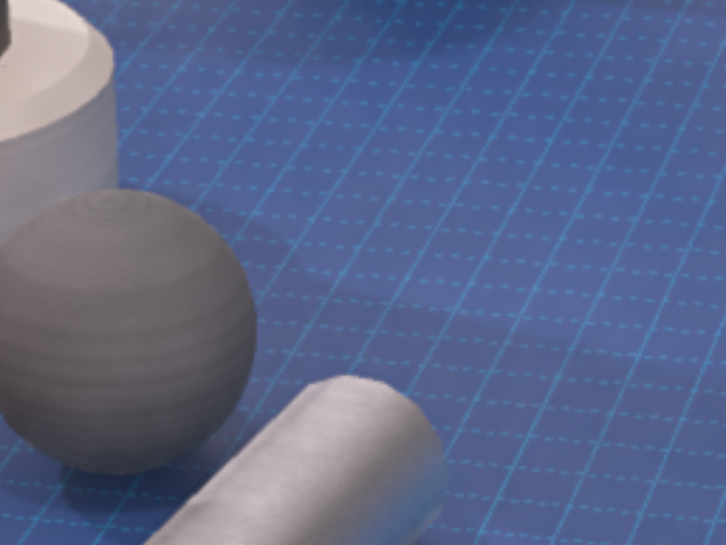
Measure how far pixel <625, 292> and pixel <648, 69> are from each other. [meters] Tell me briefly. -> 0.102 m or so.
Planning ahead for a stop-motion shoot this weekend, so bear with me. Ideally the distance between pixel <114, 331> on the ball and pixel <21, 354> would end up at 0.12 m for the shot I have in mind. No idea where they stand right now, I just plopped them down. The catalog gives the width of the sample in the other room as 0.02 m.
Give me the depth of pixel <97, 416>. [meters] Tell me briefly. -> Its depth is about 0.611 m.
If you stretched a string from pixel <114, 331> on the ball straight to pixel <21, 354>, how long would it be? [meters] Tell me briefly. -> About 0.015 m.
